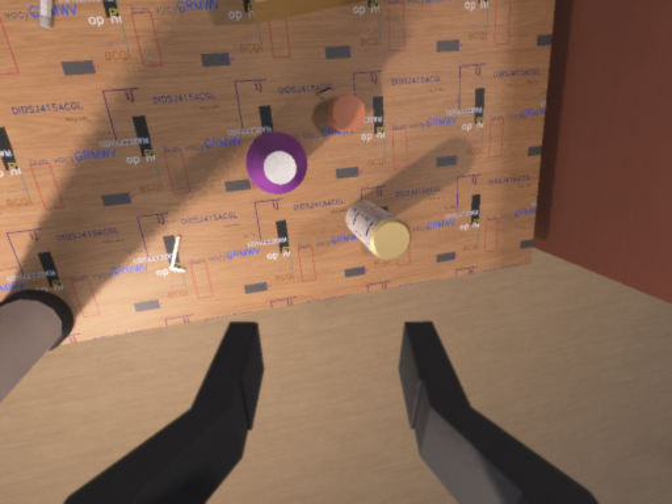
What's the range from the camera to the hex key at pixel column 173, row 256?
515 mm

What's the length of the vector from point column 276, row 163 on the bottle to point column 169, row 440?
292 mm

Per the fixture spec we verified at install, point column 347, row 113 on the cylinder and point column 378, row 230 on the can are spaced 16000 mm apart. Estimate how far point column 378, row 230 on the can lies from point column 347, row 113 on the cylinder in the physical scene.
16000 mm can't be right. It looks like about 165 mm.

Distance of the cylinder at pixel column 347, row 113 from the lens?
472 mm

